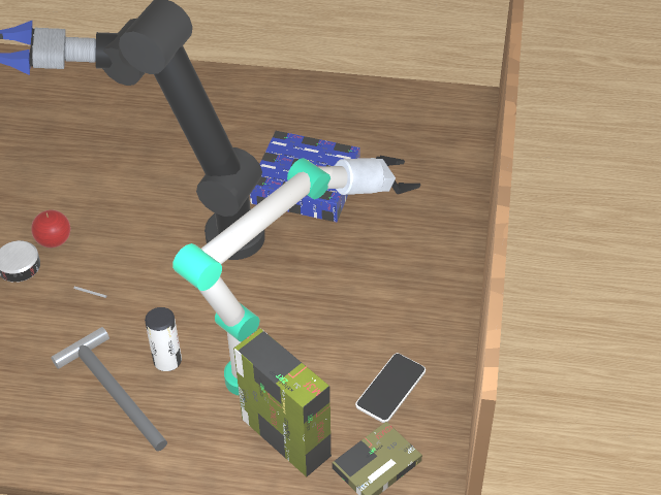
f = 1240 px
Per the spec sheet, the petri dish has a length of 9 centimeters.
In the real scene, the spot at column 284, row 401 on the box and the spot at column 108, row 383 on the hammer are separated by 40 centimeters, point to point.
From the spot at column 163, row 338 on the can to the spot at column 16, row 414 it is 30 centimeters.
